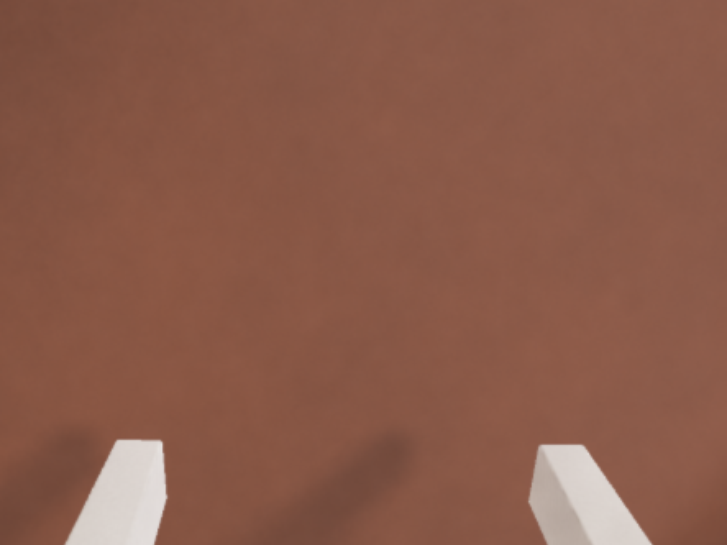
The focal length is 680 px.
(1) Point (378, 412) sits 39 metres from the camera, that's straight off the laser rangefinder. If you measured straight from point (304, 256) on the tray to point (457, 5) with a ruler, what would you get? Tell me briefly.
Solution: About 0.061 metres apart.
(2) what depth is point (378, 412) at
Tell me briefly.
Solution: 39 metres can't be right. It looks like about 0.173 metres.
